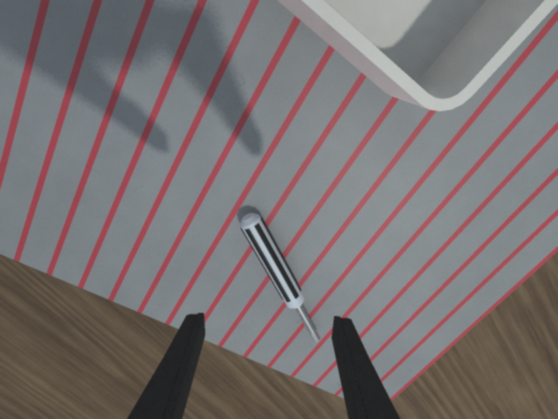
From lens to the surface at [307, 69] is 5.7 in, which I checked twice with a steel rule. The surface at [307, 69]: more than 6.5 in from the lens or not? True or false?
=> false
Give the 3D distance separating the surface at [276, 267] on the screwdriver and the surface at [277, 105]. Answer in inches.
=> 3.2
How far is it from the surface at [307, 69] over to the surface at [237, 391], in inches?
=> 8.3
